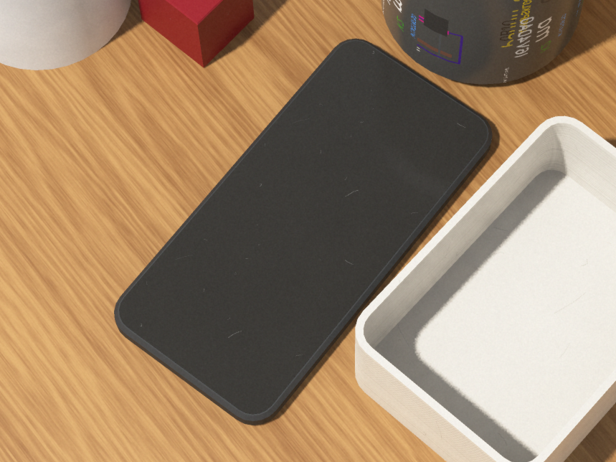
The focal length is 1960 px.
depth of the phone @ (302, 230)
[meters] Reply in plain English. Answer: It's 0.716m away.
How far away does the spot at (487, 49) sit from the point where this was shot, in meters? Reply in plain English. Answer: Somewhere near 0.716m.
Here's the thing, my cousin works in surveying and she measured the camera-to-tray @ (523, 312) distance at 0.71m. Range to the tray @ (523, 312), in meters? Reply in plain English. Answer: It's 0.71m, as stated.
